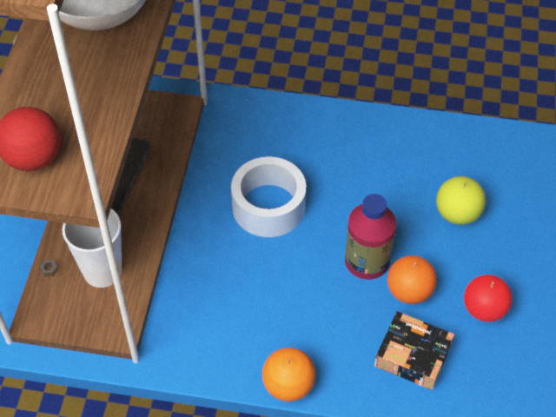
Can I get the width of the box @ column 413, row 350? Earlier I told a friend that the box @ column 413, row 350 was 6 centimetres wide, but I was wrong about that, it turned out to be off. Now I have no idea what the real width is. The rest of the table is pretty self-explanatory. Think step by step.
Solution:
Distance from the camera ≈ 128.7 cm
Edge pixels: (384, 337), (443, 362)
Span in pixels = √((443 - 384)² + (362 - 337)²) = 64 px
Focal length ≈ 1050 px
Actual span = distance from the camera · span in pixels / focal length = 128.7 · 64 / 1050 = 7.8 cm
